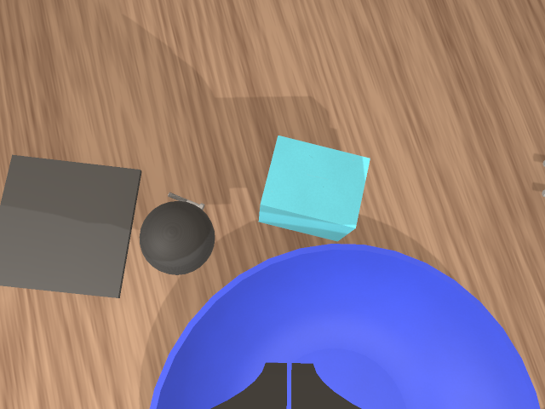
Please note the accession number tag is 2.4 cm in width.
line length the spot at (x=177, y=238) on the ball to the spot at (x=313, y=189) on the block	7 cm
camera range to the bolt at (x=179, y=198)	27 cm
